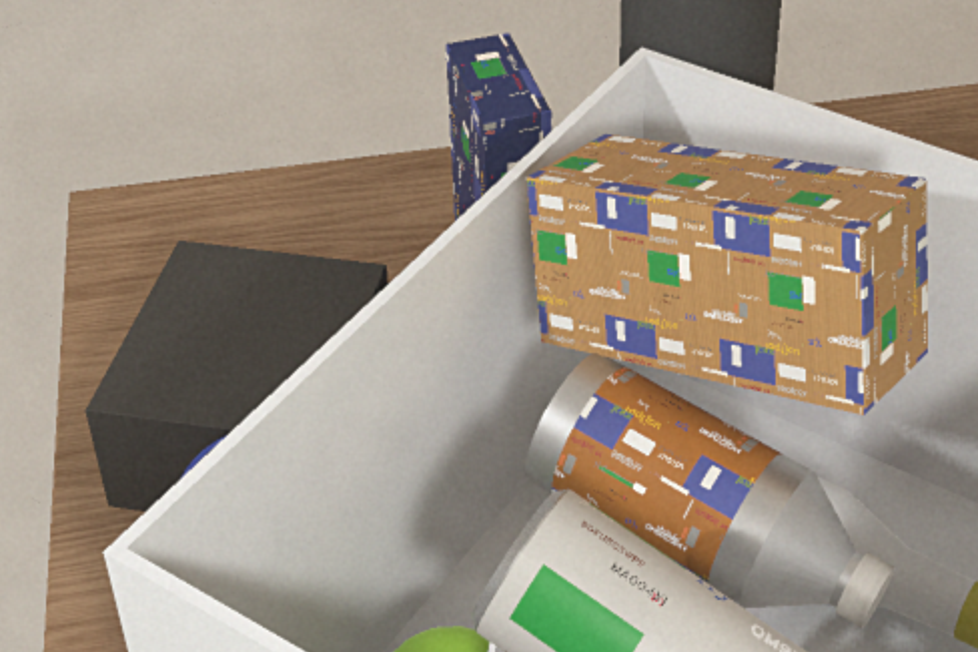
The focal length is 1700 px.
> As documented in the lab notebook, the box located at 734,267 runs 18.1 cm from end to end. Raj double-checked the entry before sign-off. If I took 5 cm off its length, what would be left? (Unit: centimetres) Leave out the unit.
13.1
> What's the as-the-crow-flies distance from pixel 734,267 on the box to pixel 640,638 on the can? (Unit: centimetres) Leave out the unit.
17.5
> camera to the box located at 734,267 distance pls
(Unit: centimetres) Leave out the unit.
73.8
